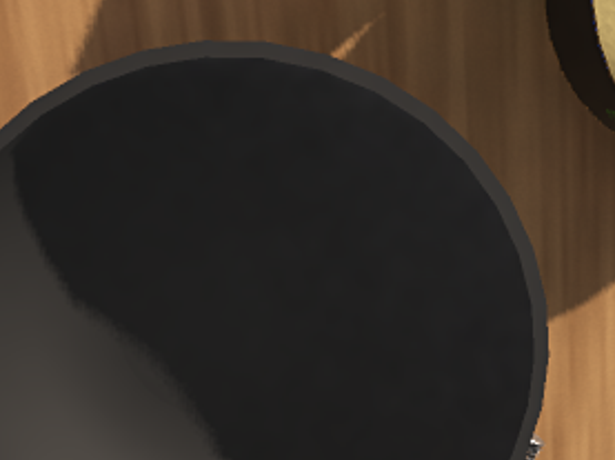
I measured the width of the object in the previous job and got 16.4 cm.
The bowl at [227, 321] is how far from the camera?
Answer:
22.3 cm
